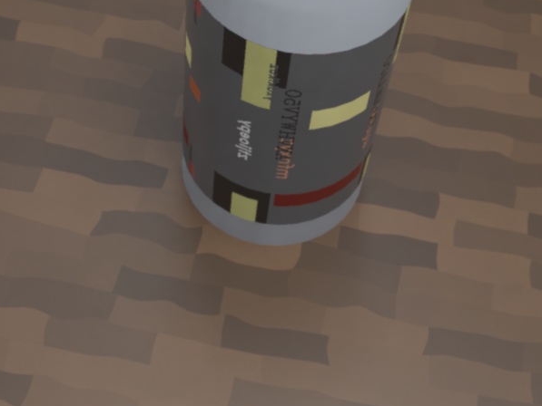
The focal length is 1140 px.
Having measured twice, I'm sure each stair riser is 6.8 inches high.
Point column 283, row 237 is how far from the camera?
15.9 inches
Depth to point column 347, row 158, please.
14.6 inches
